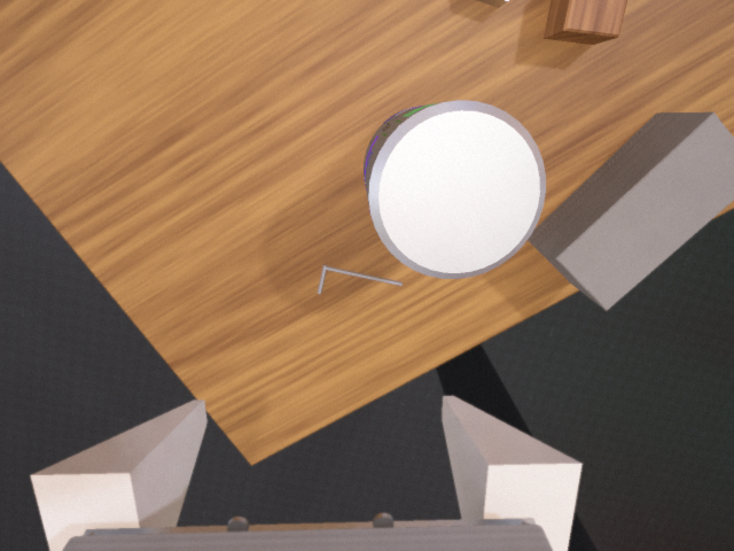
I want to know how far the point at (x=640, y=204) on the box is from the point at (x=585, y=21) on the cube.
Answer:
100 mm
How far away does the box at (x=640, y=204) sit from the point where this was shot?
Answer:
261 mm
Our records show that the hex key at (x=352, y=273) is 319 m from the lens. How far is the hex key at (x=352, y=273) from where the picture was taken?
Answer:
319 m can't be right. It looks like about 319 mm.
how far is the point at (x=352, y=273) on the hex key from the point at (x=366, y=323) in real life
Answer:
38 mm
